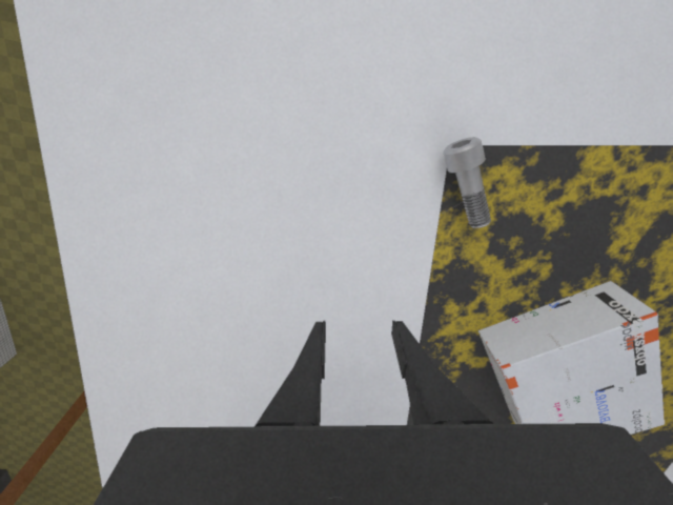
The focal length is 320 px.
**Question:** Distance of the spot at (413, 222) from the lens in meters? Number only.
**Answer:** 0.194

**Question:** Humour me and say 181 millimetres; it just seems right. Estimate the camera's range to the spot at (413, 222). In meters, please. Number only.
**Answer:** 0.194

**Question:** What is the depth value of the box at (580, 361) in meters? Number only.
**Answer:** 0.199

